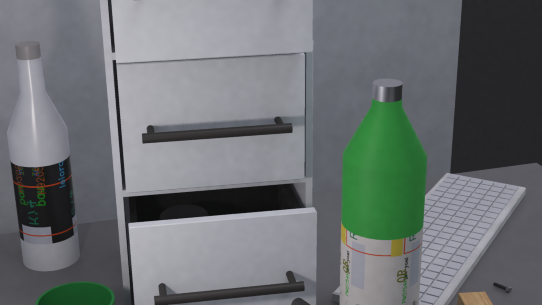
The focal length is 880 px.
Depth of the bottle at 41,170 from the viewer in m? 1.122 m.
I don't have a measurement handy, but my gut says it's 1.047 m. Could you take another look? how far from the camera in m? Roughly 1.122 m.
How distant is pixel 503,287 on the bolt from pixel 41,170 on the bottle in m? Approximately 0.604 m.
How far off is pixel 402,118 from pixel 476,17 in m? approx 4.713 m
